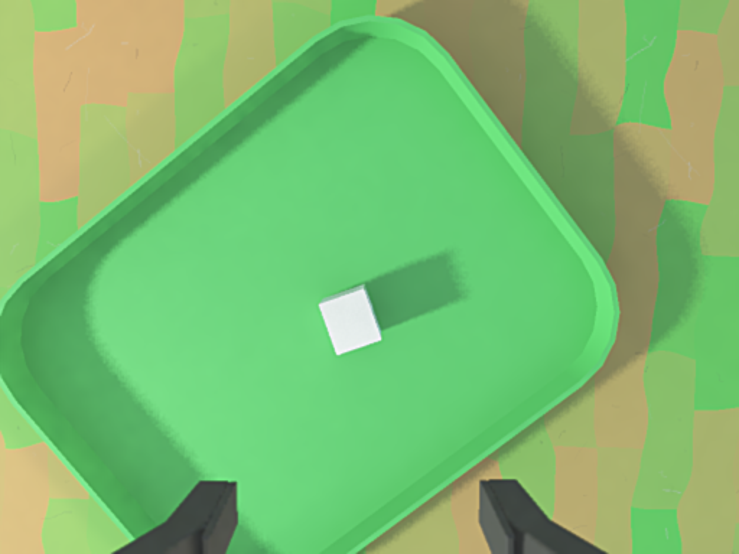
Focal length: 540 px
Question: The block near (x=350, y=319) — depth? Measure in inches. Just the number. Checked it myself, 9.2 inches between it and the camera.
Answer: 9.2

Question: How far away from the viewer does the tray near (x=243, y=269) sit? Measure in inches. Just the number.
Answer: 9.9

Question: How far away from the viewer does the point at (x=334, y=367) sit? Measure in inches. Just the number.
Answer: 10

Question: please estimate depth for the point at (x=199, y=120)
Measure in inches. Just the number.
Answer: 9.8

